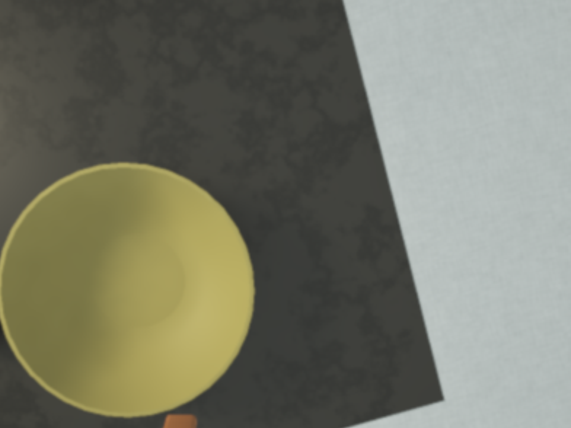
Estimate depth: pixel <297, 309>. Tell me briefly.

13.4 inches, roughly.

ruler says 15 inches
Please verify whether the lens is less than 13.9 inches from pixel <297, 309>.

No

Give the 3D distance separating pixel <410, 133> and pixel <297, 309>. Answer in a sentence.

I get 41.8 inches.

